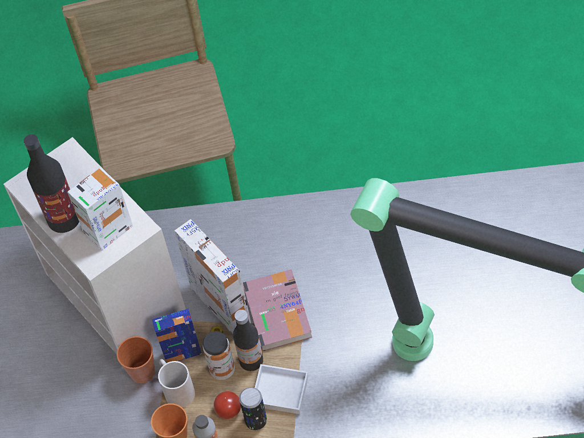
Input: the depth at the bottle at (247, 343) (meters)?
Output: 2.92
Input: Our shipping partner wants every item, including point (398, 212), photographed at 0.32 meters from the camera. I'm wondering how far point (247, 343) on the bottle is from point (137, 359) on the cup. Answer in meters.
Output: 0.32
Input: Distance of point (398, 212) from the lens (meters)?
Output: 2.58
